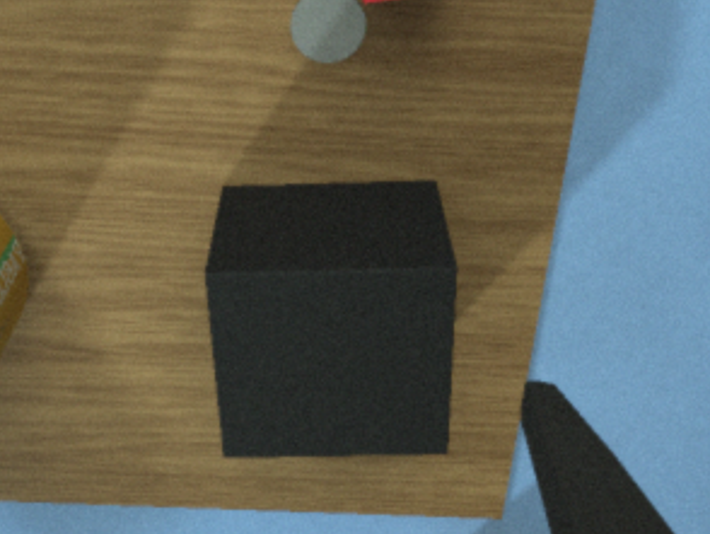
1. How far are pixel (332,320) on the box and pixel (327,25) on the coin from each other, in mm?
89
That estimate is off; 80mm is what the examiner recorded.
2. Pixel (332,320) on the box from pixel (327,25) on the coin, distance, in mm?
80
